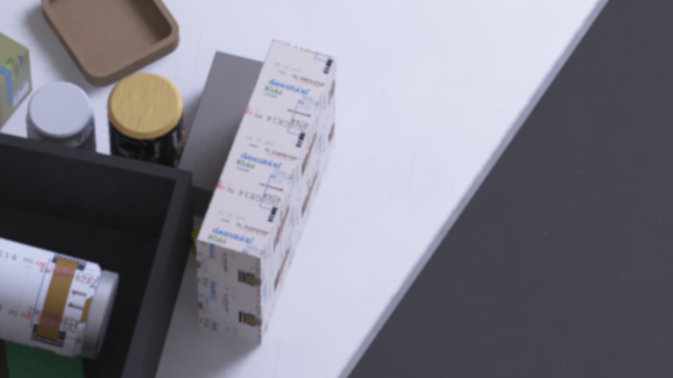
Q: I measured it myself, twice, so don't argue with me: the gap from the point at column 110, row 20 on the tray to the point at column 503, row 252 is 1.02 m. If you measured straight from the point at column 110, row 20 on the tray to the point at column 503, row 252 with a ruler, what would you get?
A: That's given as 1.02 m.
